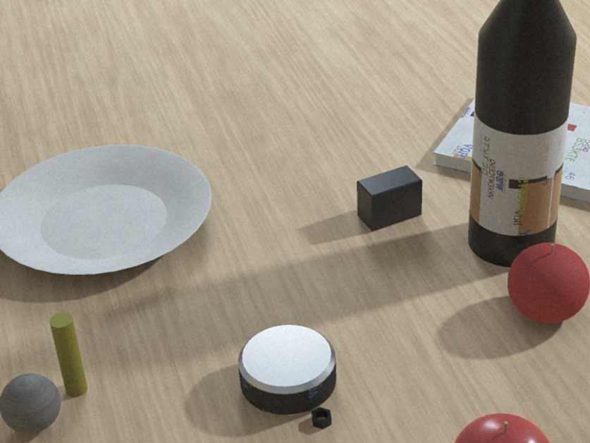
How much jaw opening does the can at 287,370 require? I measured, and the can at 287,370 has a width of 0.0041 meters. That 0.0041 meters doesn't fit this picture. I'd estimate 0.083 meters.
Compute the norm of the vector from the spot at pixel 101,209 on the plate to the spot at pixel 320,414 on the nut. 0.387 meters
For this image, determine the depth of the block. 1.189 meters
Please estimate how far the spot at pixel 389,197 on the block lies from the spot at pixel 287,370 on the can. 0.266 meters
